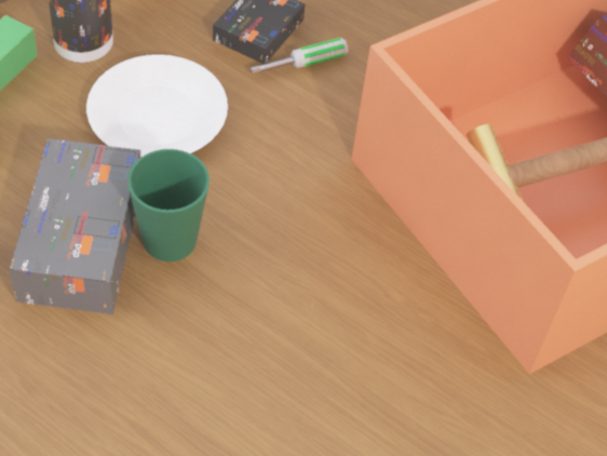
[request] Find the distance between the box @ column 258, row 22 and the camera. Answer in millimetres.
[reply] 1399 mm
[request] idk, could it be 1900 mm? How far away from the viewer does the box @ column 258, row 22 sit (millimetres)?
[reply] 1399 mm
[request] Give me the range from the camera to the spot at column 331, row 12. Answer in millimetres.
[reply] 1456 mm
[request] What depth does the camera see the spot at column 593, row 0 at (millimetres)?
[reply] 1342 mm
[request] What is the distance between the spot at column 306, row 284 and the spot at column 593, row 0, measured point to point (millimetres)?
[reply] 445 mm
